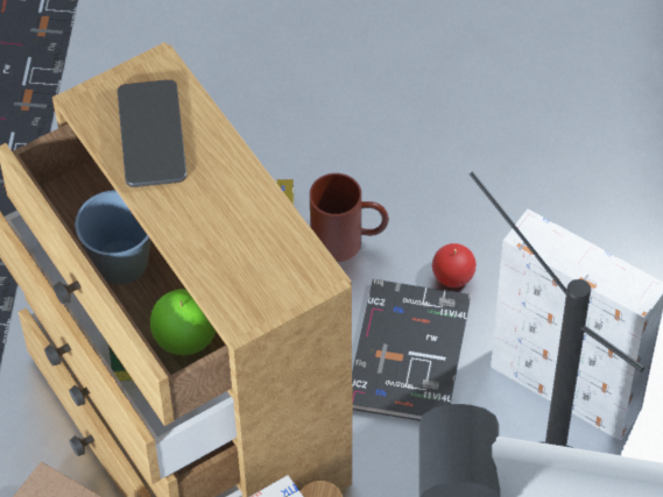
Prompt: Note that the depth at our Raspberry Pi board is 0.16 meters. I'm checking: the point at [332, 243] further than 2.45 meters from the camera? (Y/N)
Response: Y

